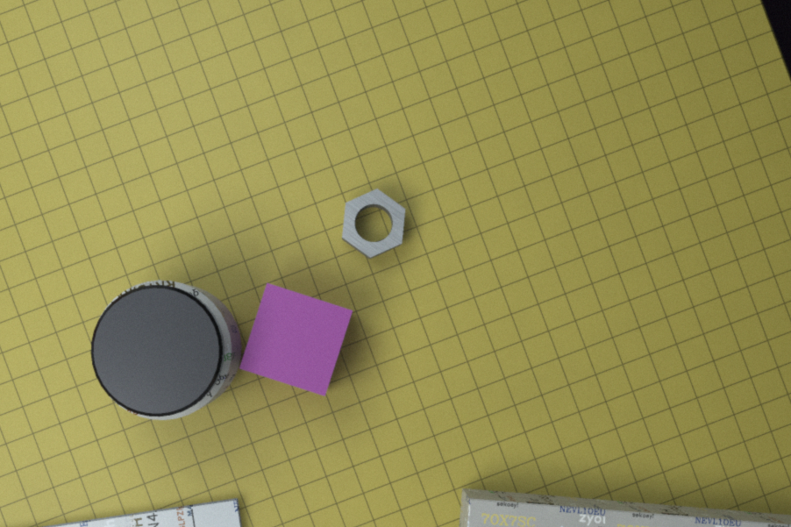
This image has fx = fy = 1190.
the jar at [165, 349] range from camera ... 68.8 centimeters
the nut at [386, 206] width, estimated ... 4.4 centimeters
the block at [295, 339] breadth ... 5.4 centimeters
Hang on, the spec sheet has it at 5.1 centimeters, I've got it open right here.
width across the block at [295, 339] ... 5.1 centimeters
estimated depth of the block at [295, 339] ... 68.5 centimeters
